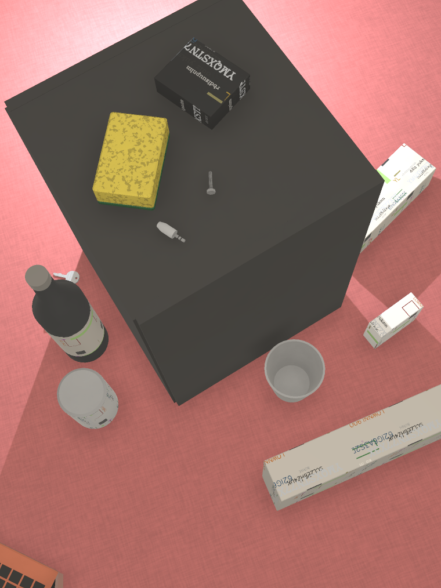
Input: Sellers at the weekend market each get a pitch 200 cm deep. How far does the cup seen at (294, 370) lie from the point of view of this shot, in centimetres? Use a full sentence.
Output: The distance from the camera to the cup seen at (294, 370) is 121.3 centimetres.
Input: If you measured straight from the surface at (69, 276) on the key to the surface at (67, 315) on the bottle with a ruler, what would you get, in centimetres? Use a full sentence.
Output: Taking depth into account, the surface at (69, 276) on the key and the surface at (67, 315) on the bottle are 24.9 centimetres apart.
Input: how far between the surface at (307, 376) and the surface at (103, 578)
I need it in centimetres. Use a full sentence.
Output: A string stretched from the surface at (307, 376) to the surface at (103, 578) would measure 43.7 centimetres.
